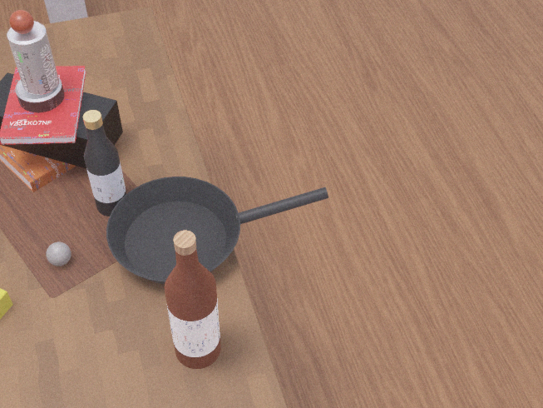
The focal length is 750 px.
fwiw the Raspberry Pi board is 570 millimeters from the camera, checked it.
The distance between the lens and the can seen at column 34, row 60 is 1328 millimeters.
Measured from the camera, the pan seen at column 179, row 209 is 1433 millimeters away.
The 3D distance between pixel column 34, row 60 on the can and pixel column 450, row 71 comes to 1926 millimeters.
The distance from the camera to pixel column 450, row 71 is 2888 millimeters.
